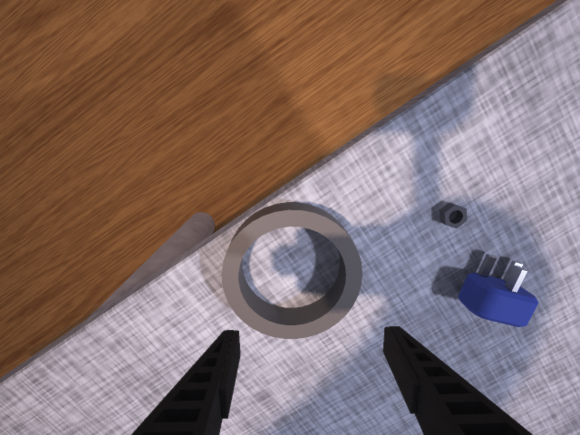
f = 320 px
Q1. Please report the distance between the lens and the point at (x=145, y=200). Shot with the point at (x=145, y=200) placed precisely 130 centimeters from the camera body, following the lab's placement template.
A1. 130 centimeters

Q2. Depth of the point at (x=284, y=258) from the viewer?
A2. 30 centimeters

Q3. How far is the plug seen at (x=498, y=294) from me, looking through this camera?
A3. 27 centimeters

